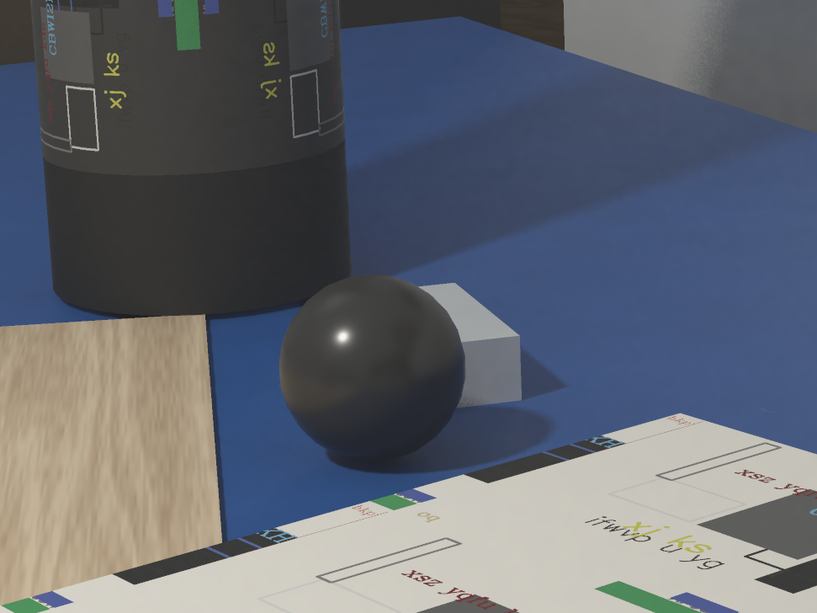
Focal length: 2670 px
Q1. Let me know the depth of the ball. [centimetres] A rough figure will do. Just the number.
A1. 59

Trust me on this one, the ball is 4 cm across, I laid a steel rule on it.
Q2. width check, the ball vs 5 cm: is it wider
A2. No

